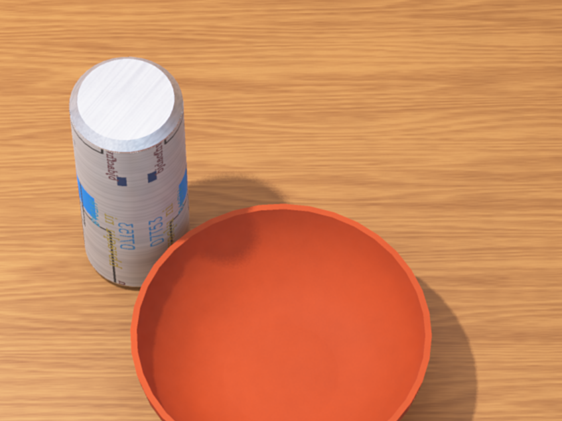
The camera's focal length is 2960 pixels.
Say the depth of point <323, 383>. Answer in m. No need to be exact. In camera coordinates, point <323, 383> has a depth of 1.4 m.
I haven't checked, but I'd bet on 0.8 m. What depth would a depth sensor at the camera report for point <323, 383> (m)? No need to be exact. Measured from the camera, point <323, 383> is 1.4 m away.
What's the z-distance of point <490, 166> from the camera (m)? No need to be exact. Relative to the camera, point <490, 166> sits at a depth of 1.5 m.
